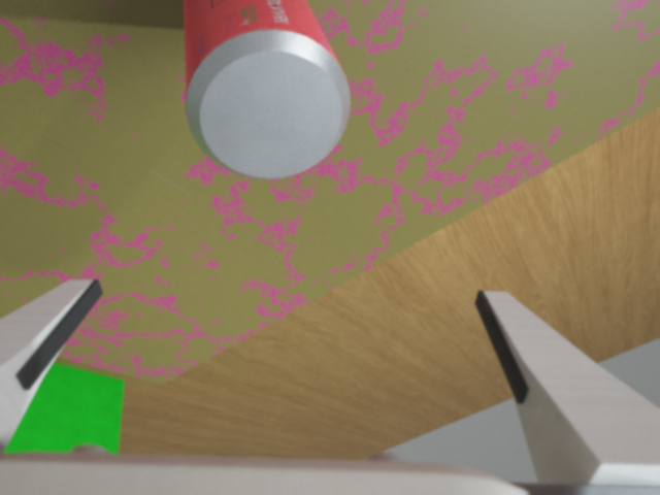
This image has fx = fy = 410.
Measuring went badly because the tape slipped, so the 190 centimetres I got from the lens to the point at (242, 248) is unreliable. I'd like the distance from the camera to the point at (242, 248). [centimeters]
The point at (242, 248) sits about 37.1 centimetres away.
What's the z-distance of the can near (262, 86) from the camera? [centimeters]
Approximately 12.2 centimetres.
